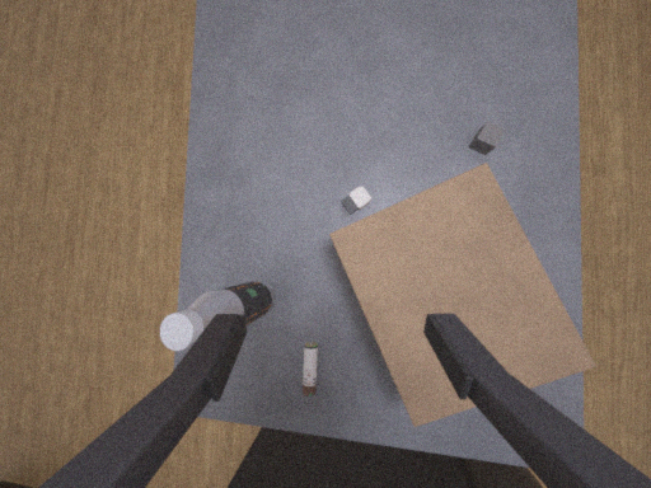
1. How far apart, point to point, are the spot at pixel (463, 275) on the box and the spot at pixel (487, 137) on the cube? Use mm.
About 181 millimetres apart.
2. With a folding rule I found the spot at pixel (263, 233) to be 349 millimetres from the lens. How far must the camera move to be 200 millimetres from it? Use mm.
That would be 149 millimetres.
